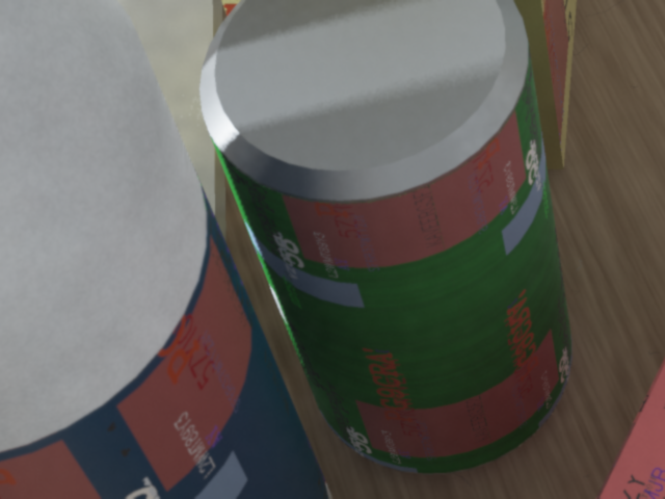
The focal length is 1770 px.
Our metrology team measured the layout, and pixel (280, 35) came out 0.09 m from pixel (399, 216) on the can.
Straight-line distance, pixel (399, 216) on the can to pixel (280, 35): 0.09 m.
